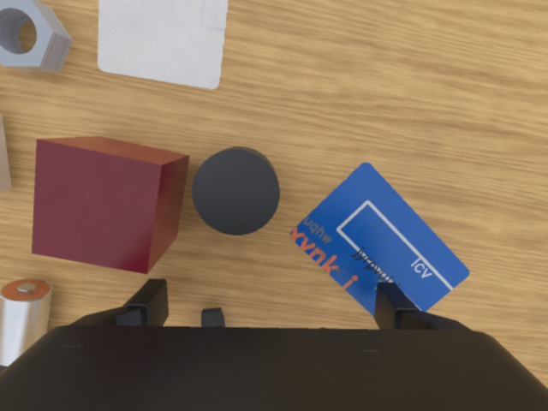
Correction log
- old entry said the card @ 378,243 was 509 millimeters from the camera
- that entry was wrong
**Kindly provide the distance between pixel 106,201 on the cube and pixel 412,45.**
144 millimeters.

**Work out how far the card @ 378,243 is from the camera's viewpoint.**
165 millimeters.

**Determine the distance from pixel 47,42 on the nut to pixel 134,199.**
76 millimeters.

